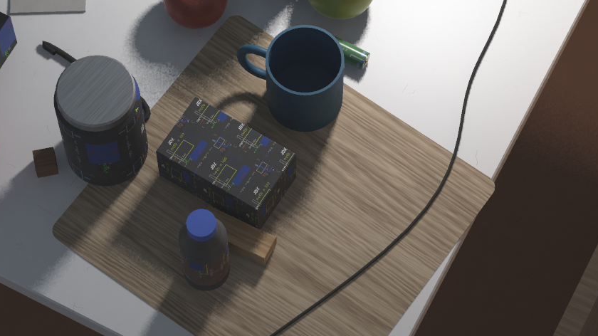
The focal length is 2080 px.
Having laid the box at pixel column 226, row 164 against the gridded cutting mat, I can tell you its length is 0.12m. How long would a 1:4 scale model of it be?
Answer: 0.03m
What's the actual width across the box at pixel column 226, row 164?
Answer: 0.08m
